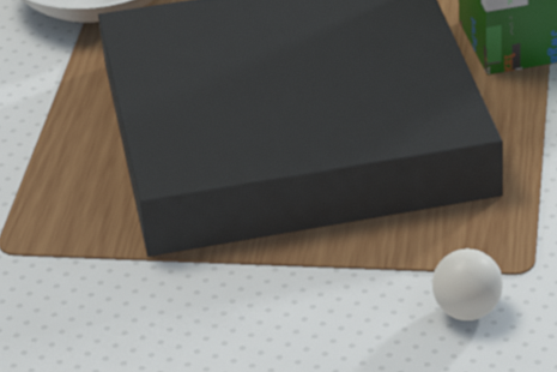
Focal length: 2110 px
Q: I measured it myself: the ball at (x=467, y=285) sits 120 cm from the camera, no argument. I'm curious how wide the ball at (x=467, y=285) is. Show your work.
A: Distance from the camera ≈ 120.0 cm, as given
Opposite edges: (433, 285), (502, 285)
Size in the image = 502 - 433 = 69 px
True size = distance from the camera · size in the image / focal length = 120.0 · 69 / 2110 = 3.9 cm
